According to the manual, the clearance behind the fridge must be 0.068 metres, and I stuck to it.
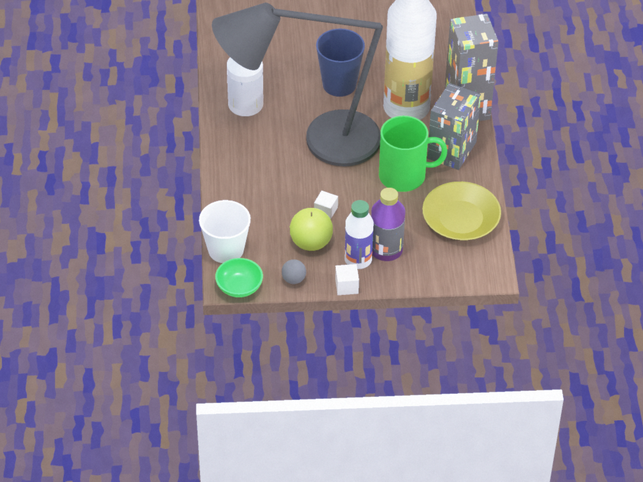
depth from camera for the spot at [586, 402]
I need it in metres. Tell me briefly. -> The camera is separated from the spot at [586, 402] by 4.54 metres.
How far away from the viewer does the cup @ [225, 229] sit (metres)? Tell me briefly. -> The camera sees the cup @ [225, 229] at a depth of 3.61 metres.
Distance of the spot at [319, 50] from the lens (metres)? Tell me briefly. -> The camera sees the spot at [319, 50] at a depth of 3.82 metres.
